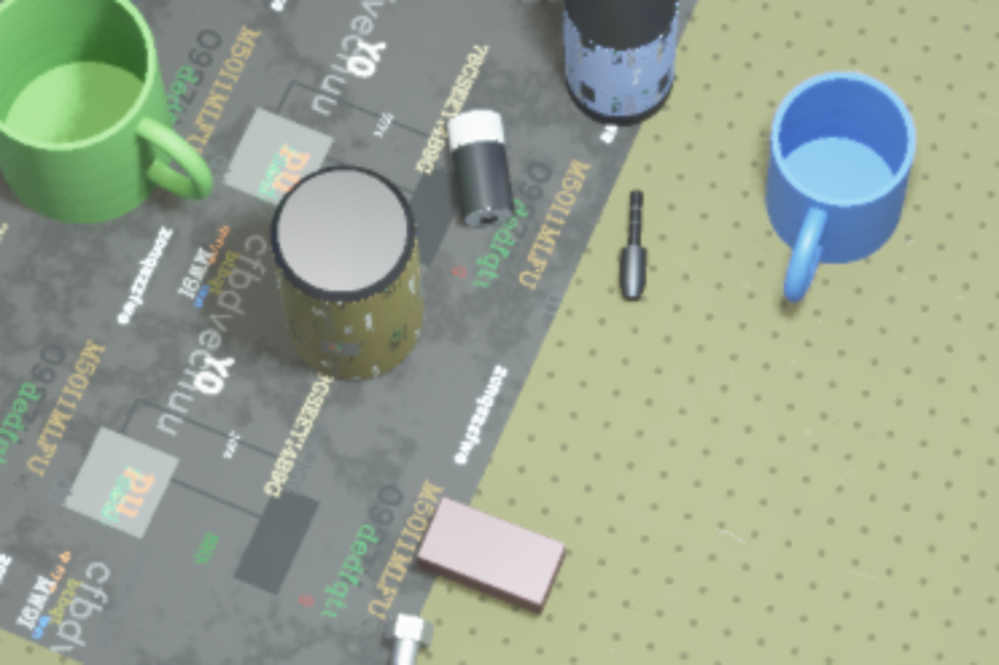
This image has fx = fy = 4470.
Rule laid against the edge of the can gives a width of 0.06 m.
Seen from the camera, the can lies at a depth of 1.88 m.
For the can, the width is 0.06 m.
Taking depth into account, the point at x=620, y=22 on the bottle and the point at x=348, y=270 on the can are 0.16 m apart.
